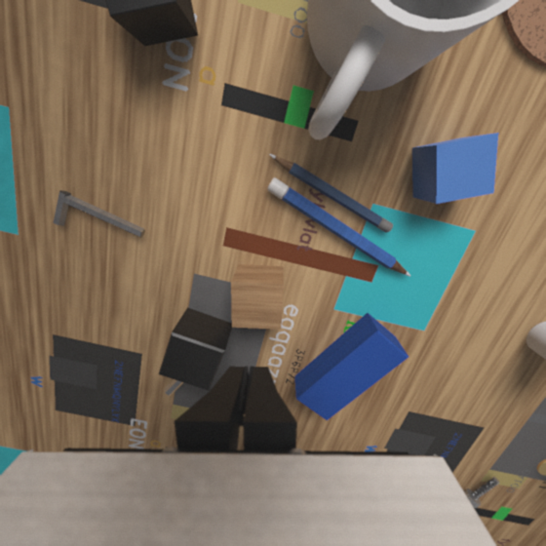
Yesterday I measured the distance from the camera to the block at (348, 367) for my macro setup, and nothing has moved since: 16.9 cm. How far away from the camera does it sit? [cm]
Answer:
16.9 cm.
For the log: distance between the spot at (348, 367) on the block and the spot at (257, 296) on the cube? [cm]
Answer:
7 cm.
